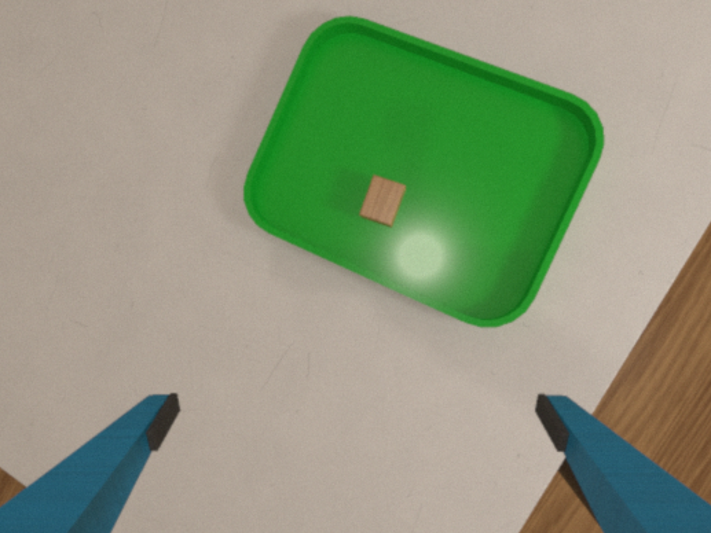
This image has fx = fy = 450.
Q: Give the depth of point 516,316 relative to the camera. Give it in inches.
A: 13.1 inches.
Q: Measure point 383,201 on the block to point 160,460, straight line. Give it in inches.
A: 11.5 inches.
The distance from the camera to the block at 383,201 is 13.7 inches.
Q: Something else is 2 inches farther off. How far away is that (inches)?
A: 15.7 inches.
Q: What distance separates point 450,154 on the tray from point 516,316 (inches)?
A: 5.4 inches.
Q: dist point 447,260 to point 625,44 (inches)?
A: 8.3 inches.
